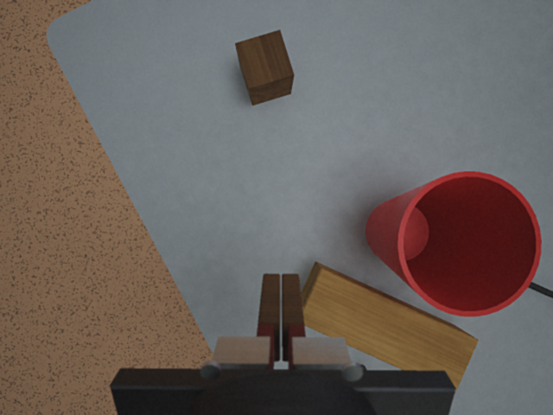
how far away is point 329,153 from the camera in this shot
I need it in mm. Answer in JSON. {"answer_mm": 243}
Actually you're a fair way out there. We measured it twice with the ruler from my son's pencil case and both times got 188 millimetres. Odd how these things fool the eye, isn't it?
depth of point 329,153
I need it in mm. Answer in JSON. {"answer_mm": 188}
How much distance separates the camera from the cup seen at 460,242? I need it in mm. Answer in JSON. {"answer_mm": 160}
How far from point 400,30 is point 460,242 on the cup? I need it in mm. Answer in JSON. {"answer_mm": 142}
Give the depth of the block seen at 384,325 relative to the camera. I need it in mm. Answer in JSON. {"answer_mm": 164}
